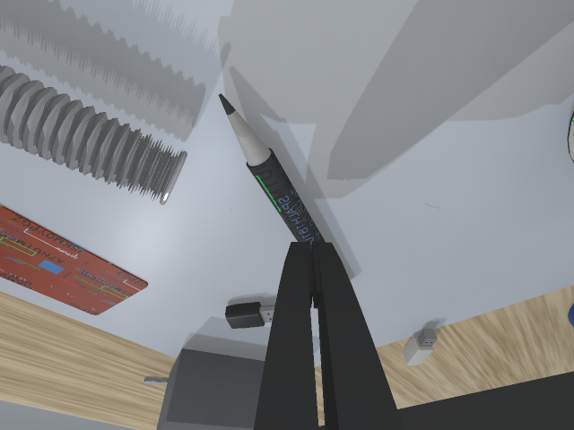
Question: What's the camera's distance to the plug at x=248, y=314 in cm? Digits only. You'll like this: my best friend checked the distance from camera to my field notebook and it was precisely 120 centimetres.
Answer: 18.3

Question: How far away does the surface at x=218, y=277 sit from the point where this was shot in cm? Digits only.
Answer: 17.1

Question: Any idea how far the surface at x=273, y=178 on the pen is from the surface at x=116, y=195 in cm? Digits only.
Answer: 6.9

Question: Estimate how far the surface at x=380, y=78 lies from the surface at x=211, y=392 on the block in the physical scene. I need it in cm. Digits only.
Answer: 22.2

